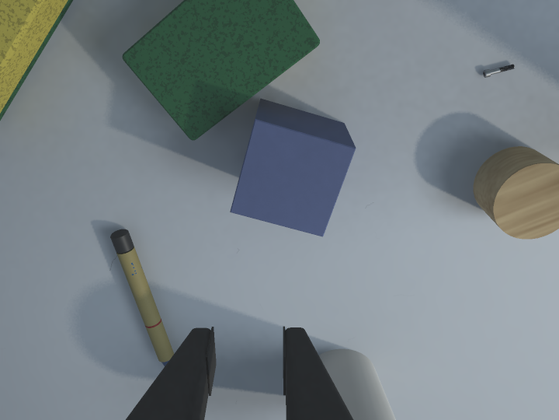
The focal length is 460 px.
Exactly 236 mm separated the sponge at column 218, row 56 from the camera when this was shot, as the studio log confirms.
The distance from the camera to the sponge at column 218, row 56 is 236 mm.
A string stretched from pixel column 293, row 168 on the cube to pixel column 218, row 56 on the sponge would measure 69 mm.
